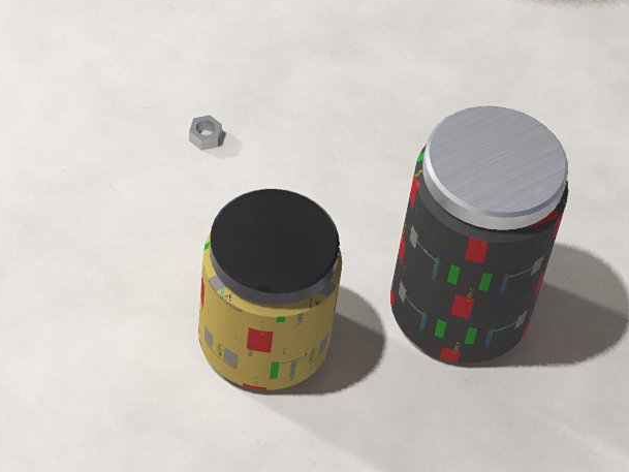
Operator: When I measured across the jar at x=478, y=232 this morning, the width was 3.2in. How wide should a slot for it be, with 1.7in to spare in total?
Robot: 4.9in
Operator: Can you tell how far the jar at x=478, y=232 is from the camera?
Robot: about 39.7in
